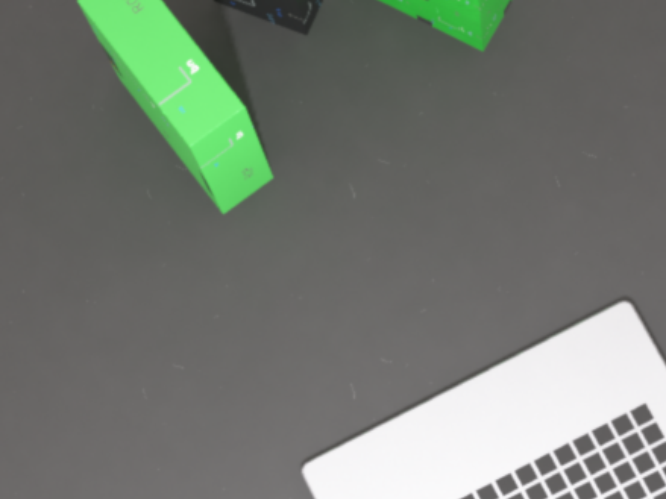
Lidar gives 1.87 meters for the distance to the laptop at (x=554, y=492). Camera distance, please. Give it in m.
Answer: 1.87 meters
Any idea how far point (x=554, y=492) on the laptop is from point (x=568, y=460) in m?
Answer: About 0.03 meters
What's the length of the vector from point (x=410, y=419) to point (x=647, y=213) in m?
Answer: About 0.28 meters
